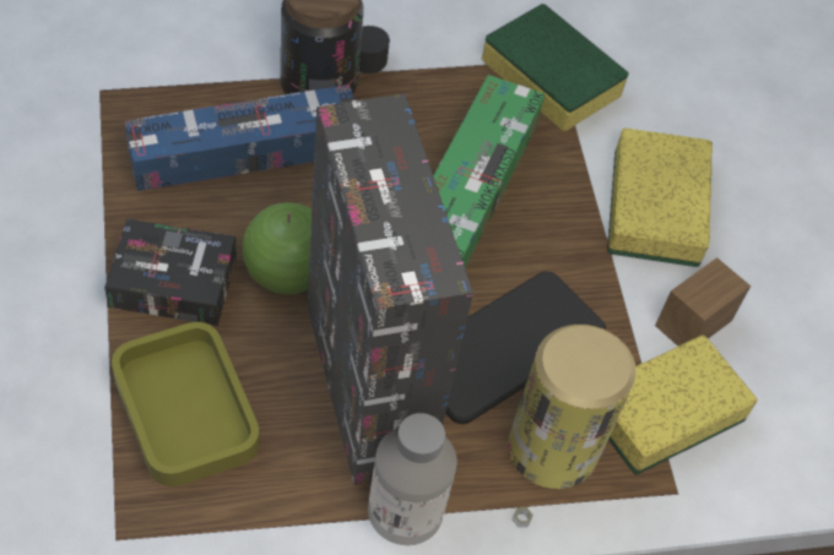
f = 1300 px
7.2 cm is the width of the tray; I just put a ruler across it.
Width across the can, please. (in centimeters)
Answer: 5.2cm wide.
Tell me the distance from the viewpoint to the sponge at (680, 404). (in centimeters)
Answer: That's 79cm.
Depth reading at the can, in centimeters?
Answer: The camera is 70.6cm from the can.
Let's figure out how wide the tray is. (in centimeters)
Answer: 7.2cm
